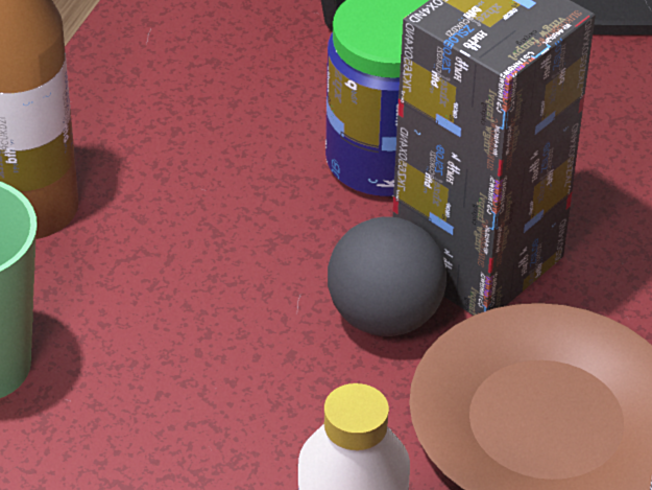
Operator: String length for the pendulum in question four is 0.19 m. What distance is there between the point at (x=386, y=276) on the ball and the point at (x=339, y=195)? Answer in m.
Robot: 0.136 m
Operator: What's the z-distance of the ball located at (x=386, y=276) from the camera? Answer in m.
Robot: 1.202 m
